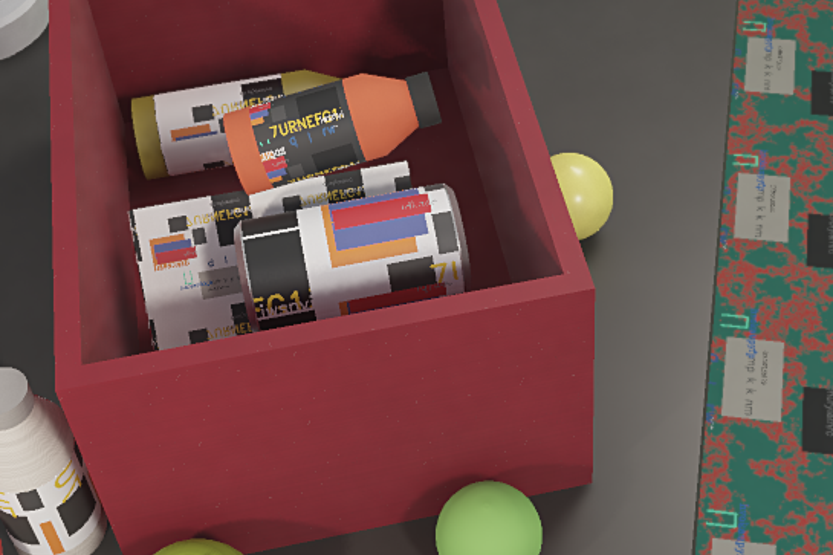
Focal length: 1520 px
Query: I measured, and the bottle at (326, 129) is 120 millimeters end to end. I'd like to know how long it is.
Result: 120 millimeters.
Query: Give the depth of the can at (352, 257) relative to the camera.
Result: The camera is 844 millimeters from the can at (352, 257).
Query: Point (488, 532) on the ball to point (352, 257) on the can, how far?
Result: It comes to 167 millimeters.
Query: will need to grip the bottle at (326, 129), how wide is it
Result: 49 millimeters
